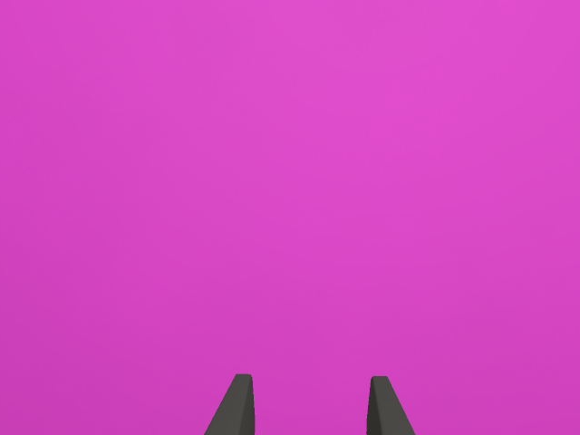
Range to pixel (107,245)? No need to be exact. Around 14 centimetres.
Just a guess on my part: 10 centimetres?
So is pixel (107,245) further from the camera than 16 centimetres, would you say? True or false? False.
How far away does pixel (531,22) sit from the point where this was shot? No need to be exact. Around 12 centimetres.
